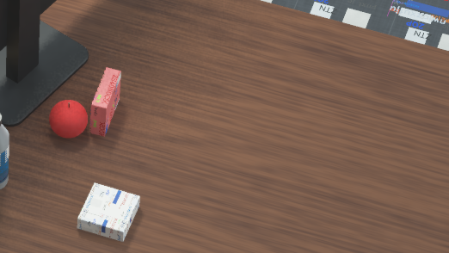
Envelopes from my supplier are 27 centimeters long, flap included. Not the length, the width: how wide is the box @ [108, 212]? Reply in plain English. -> 8 centimeters, roughly.
